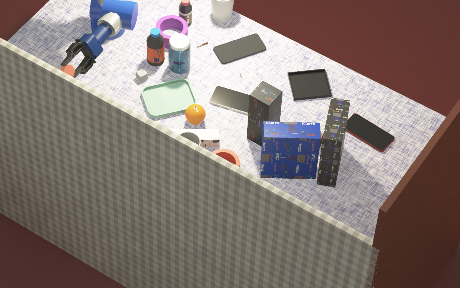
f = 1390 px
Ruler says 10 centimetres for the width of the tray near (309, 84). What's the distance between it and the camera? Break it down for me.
Real span = 10.0 cm (given)
Edge pixels: (290, 86), (328, 82)
Apparent span = √((328 - 290)² + (86 - 82)²) = 38 px
Distance from the camera = focal length · real span / apparent span = 1390 · 10.0 / 38 = 365.8 cm
